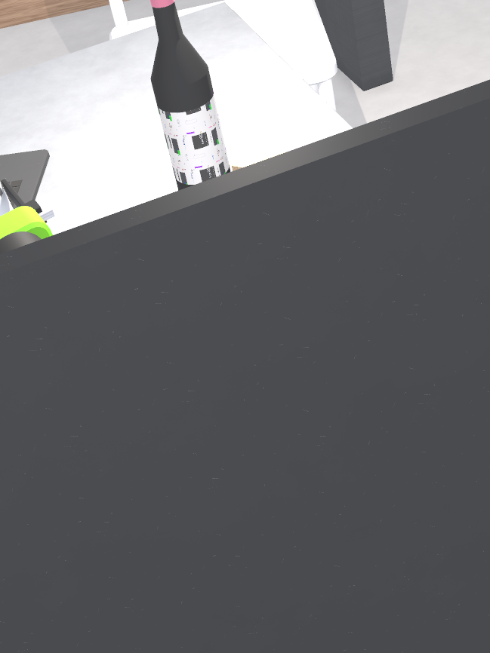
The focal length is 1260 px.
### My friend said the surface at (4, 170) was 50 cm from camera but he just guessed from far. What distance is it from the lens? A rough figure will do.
188 cm.

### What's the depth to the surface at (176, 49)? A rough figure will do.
159 cm.

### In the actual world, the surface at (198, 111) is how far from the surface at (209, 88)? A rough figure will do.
3 cm.

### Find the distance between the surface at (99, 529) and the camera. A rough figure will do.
83 cm.

